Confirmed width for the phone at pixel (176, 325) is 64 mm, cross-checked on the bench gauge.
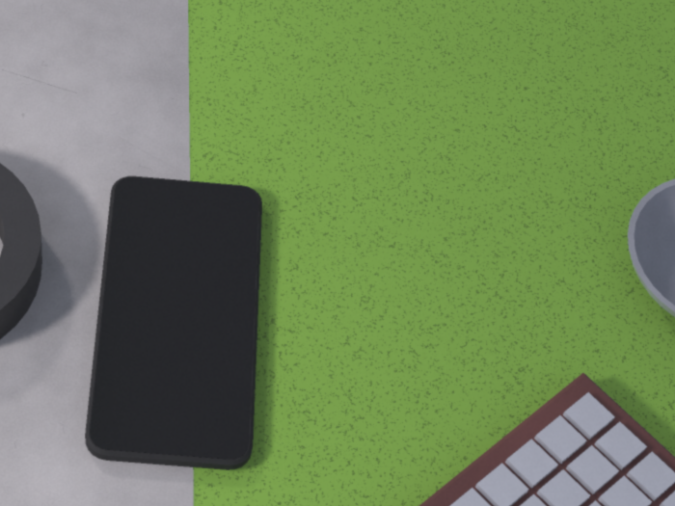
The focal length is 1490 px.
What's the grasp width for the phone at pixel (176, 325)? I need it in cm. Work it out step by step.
Physical span ≈ 6.4 cm (as stated)
No estimate is needed, so the answer is 6.4 cm.
